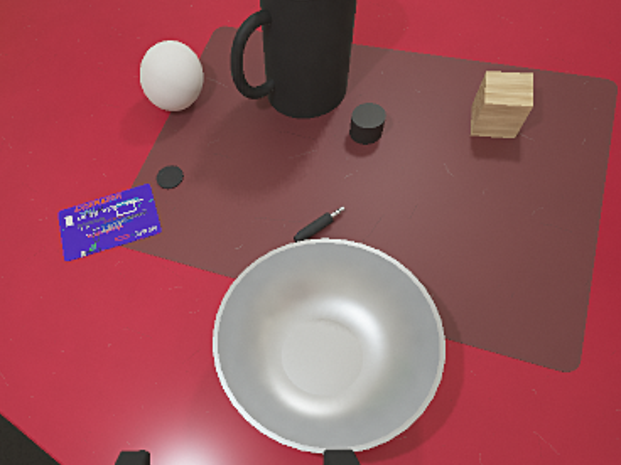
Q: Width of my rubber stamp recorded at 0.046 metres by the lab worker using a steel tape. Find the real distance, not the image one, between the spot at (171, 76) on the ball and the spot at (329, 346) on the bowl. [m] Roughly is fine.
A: Around 0.26 metres, point to point.
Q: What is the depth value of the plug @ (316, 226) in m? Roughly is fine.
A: 0.38 metres from the camera.
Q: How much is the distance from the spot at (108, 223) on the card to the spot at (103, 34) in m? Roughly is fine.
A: I get 0.24 metres.
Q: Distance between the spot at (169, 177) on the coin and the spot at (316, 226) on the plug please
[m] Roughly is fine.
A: ~0.14 metres
